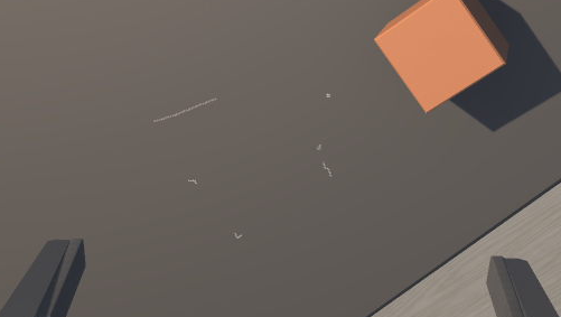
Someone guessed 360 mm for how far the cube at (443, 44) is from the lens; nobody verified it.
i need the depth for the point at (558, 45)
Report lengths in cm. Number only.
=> 32.7
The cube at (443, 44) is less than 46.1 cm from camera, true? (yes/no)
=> Yes
